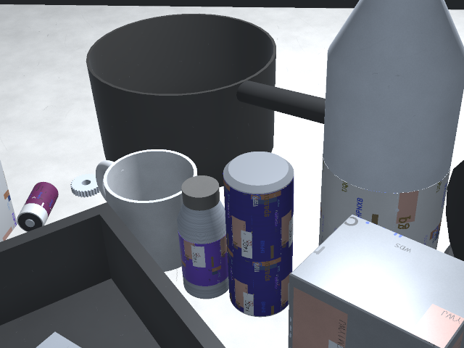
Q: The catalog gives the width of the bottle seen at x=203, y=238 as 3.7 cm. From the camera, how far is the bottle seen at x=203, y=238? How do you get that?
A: Physical span = 3.7 cm (your figure)
Edge pixels: (179, 238), (225, 236)
Span in the image = sqrt((225 - 179)^2 + (238 - 236)^2) = 46 px
Focal length: about 710 px
Depth = focal length * physical span / span in the image = 710 * 3.7 / 46 = 57.1 cm
